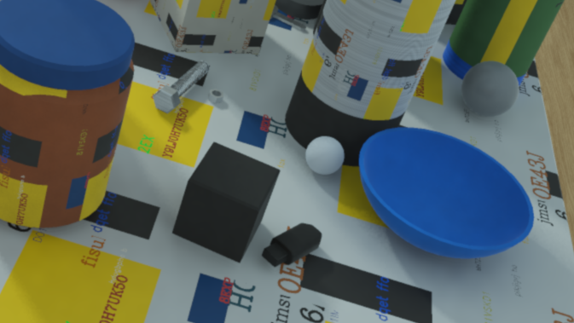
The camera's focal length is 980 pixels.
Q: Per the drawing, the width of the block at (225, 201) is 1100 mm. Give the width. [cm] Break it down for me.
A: 1100 mm can't be right, so I'll go by the picture.
Distance from the camera: about 53.5 cm
Edge pixels: (187, 185), (262, 217)
Size in pixels = sqrt((262 - 187)^2 + (217 - 185)^2) = 82 px
True size = distance from the camera * size in pixels / focal length = 53.5 * 82 / 980 = 4.5 cm
